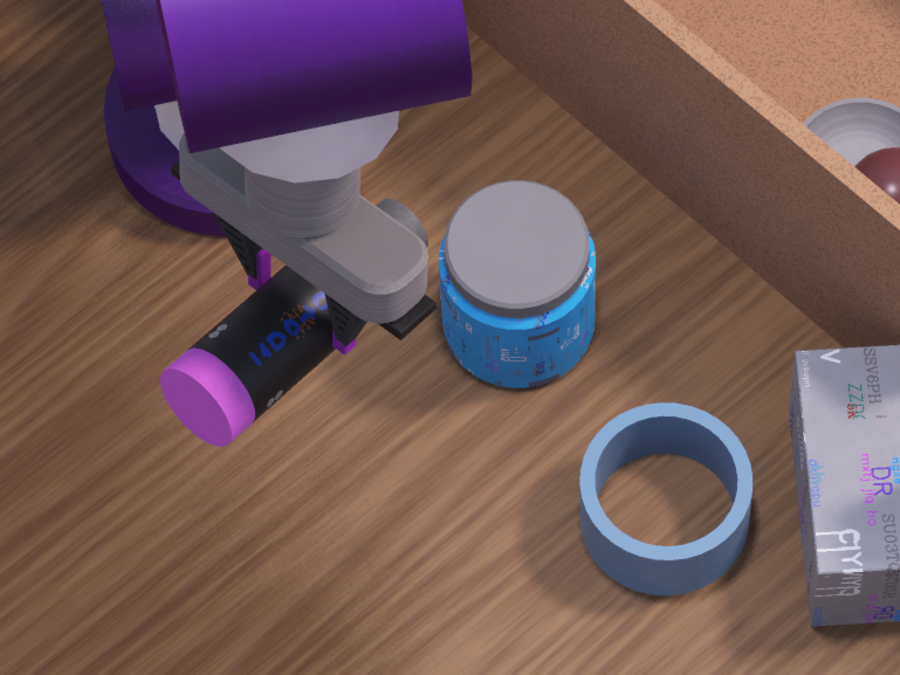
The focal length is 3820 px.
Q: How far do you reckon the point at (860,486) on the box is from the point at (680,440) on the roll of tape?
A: 0.4 ft.
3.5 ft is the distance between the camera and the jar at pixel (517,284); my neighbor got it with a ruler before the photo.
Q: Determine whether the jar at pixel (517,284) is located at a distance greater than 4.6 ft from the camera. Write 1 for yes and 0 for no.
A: 0
